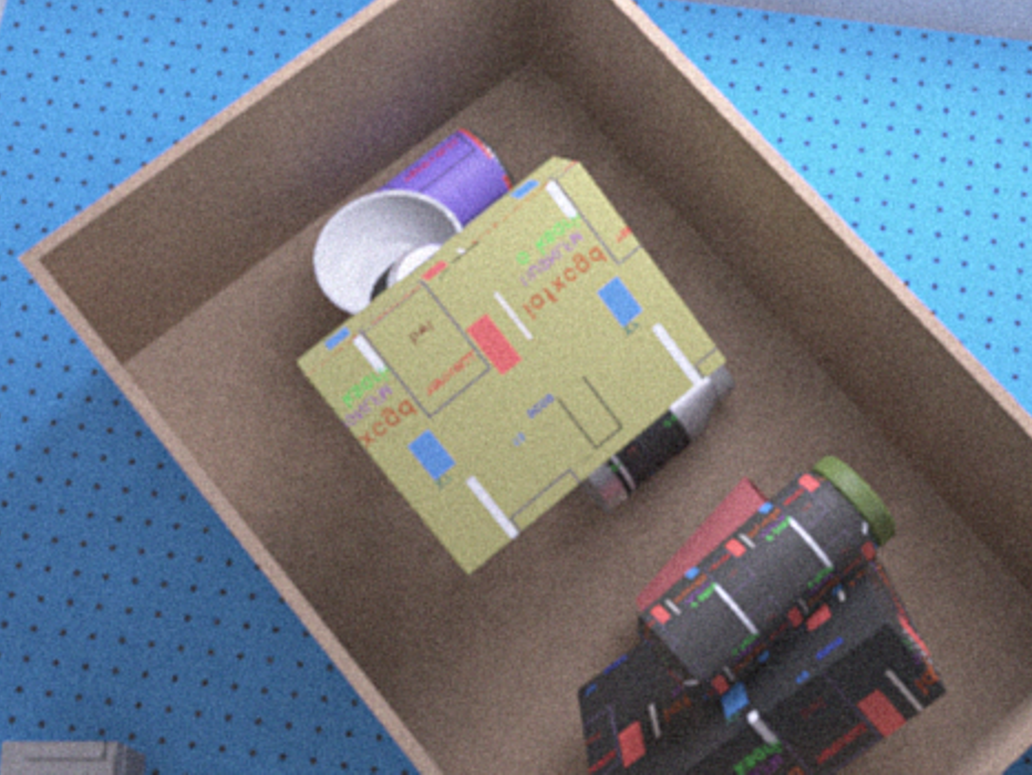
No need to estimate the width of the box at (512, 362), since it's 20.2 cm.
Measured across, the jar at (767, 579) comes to 6.5 cm.
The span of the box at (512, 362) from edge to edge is 20.2 cm.
